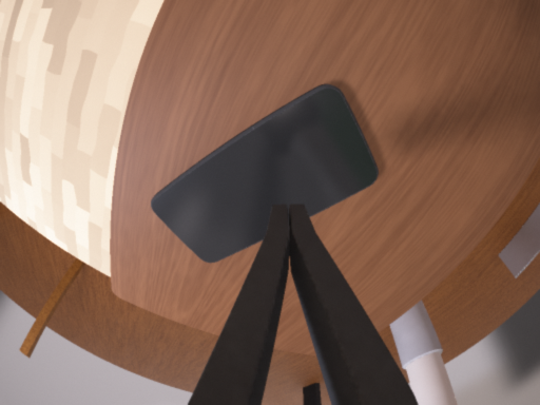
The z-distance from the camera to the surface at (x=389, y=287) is 22.5 centimeters.
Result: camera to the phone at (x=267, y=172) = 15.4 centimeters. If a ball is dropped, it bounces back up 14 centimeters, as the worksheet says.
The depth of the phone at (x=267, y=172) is 15.4 centimeters.
